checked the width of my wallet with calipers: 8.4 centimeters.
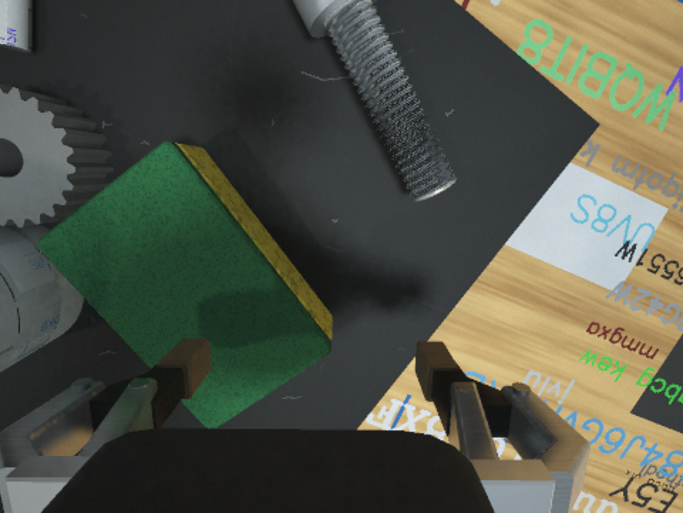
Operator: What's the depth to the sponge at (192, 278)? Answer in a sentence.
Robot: Measured from the camera, the sponge at (192, 278) is 13.9 centimeters away.
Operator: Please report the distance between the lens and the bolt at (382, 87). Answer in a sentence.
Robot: The depth of the bolt at (382, 87) is 13.5 centimeters.
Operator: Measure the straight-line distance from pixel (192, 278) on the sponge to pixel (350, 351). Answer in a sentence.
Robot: As the crow flies, pixel (192, 278) on the sponge to pixel (350, 351) is 8.4 centimeters.
